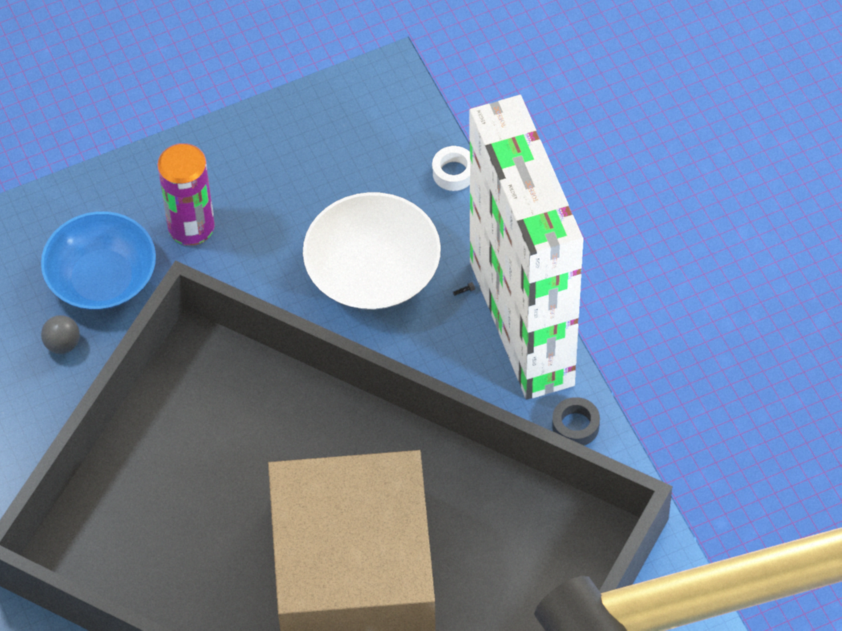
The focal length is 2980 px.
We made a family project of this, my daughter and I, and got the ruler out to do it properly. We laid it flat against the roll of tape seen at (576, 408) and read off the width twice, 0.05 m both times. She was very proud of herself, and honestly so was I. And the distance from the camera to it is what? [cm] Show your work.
Physical size: about 5.0 cm (your figure)
Edges: (555, 409), (598, 428)
Size in pixels = sqrt((598 - 555)^2 + (428 - 409)^2) = 47 px
Distance = focal length * physical size / size in pixels = 2980 * 5.0 / 47 = 317.0 cm
